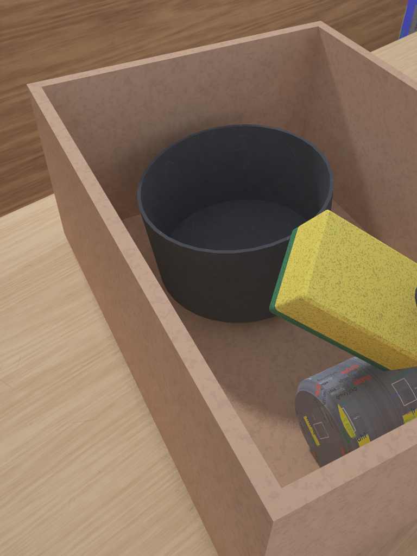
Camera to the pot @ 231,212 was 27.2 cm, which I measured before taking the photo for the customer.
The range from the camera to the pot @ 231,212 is 27.2 cm.
